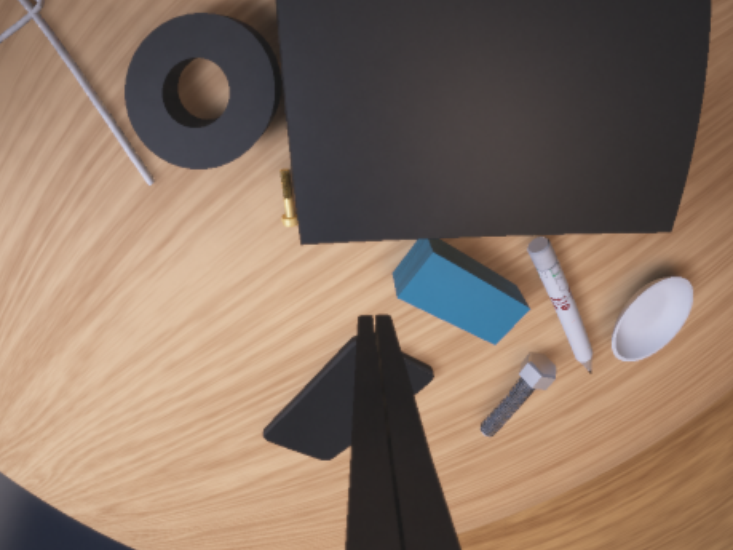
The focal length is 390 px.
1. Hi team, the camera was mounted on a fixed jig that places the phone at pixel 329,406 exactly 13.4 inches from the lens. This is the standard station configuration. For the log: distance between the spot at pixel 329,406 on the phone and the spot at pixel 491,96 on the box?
Straight line: 11.2 inches.
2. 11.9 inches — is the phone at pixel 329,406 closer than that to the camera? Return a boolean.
false
